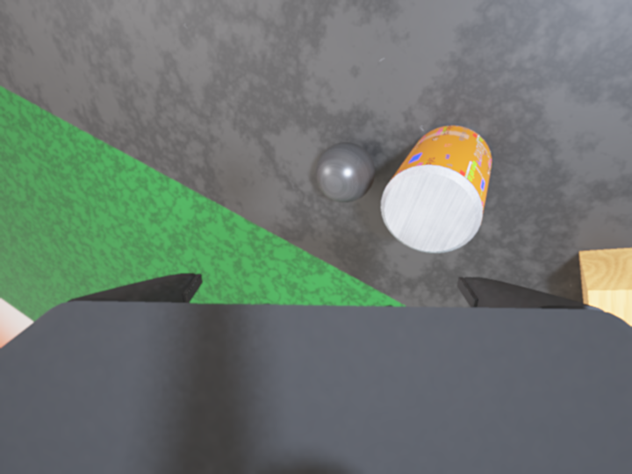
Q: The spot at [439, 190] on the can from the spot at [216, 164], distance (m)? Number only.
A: 0.332
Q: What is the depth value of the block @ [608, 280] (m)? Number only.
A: 0.291
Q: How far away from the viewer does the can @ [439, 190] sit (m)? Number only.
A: 0.249
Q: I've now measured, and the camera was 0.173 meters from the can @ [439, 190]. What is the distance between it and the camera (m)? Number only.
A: 0.173
